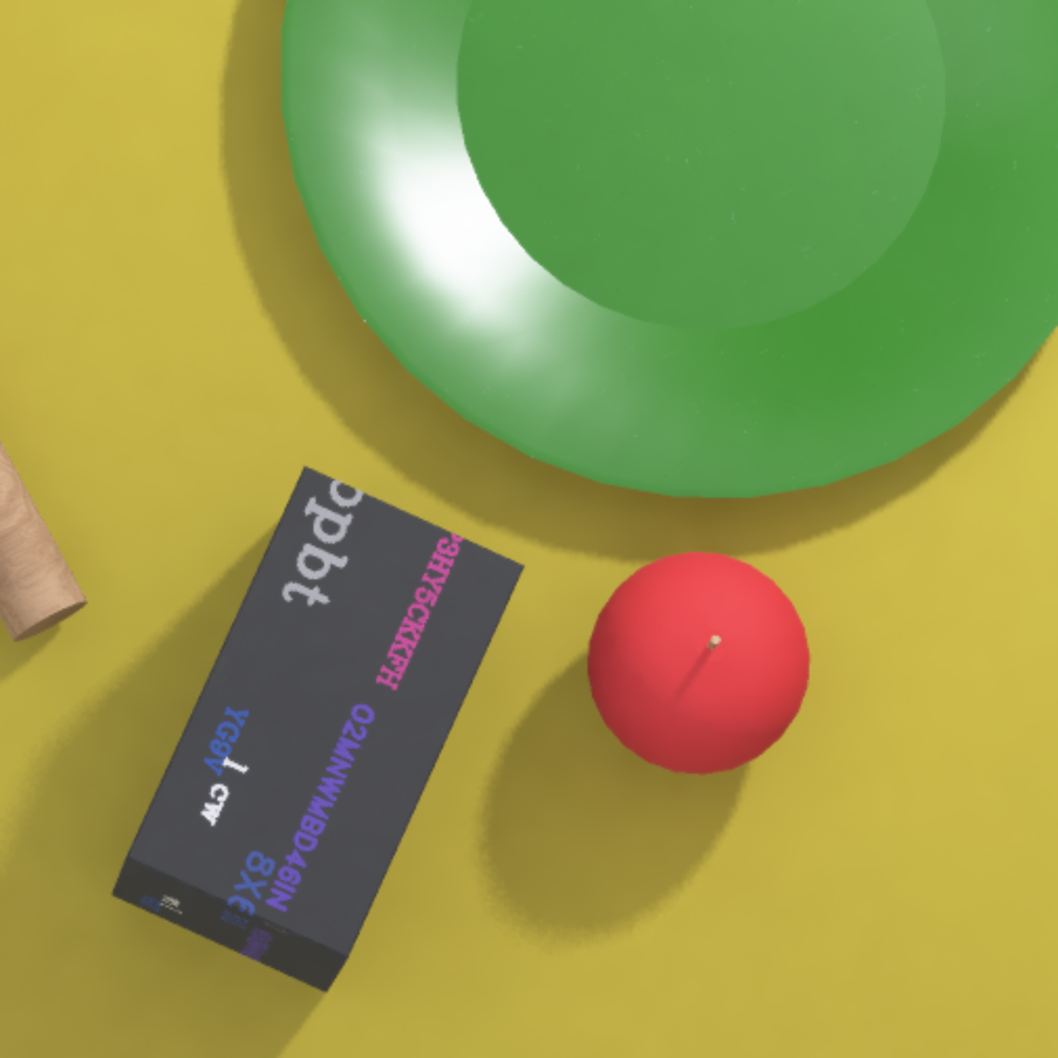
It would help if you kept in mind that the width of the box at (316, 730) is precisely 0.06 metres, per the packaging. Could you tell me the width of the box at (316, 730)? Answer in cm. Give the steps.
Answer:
True size = 6.0 cm (your figure)
So the width is 6.0 cm.
